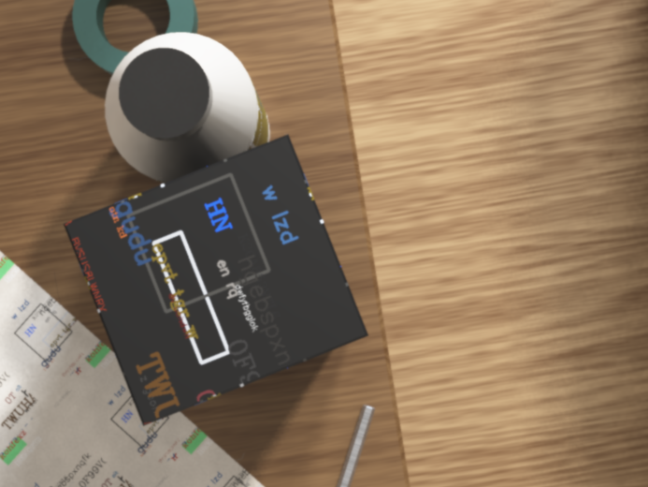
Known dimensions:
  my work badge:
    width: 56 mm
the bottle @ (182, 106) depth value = 475 mm.
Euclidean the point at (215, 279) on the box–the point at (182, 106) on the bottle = 65 mm.
